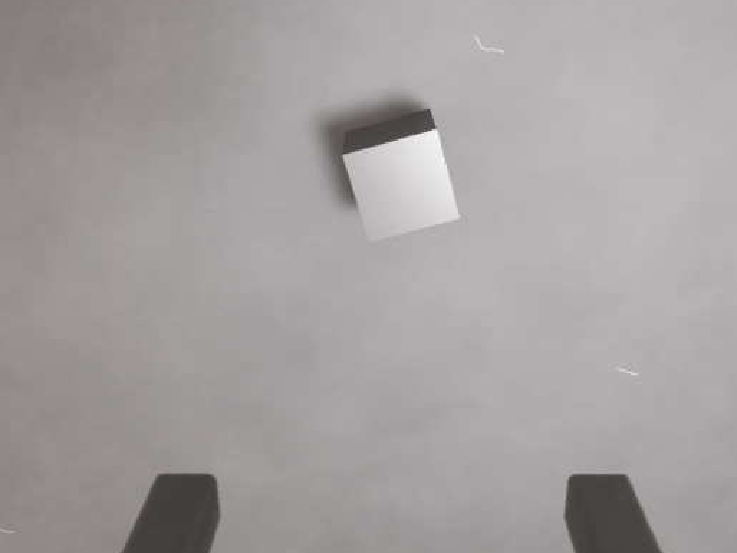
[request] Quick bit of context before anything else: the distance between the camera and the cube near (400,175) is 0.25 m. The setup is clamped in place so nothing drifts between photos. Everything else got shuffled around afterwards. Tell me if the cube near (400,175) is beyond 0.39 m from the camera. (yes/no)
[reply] No
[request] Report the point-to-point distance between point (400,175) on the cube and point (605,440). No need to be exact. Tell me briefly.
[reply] 0.16 m
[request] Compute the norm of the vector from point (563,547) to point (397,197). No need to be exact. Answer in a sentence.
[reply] I get 0.2 m.
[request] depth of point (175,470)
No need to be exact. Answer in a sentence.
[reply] The depth is 0.34 m.
